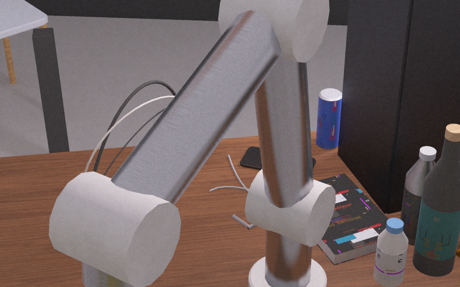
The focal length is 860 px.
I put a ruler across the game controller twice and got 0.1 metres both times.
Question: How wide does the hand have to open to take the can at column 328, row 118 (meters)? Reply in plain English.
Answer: Measured across, the can at column 328, row 118 comes to 0.05 metres.

